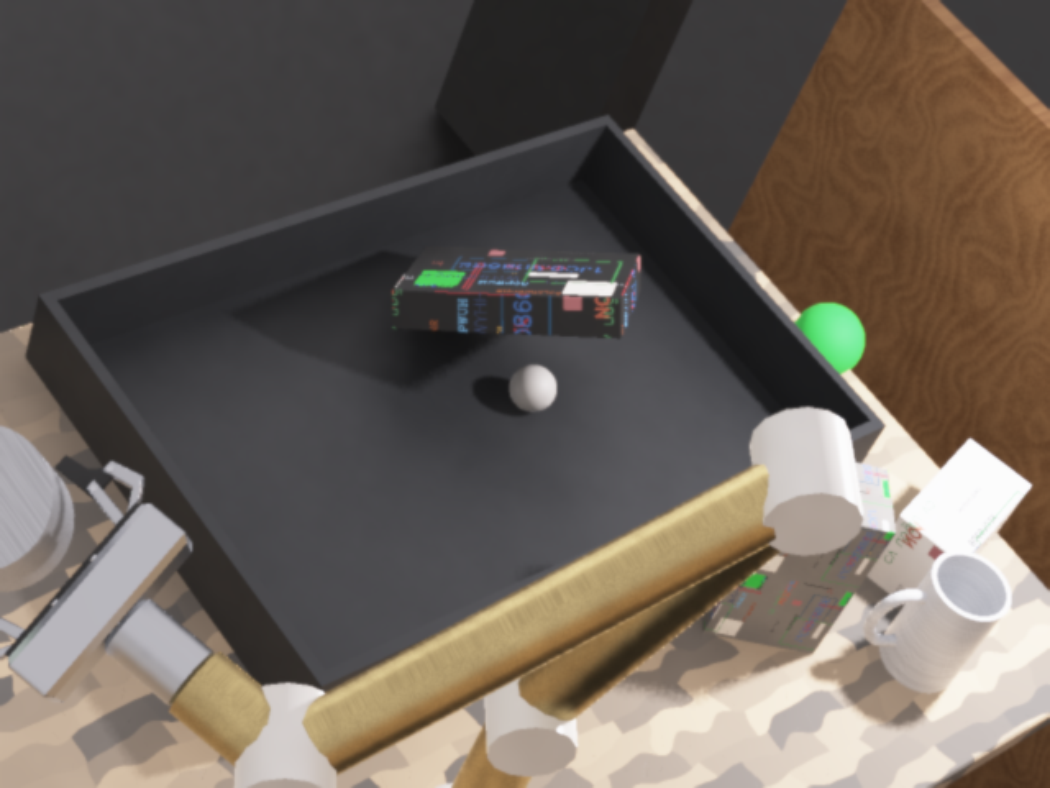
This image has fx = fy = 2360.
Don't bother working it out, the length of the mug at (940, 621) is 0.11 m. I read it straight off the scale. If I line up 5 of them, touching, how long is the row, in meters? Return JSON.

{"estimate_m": 0.55}

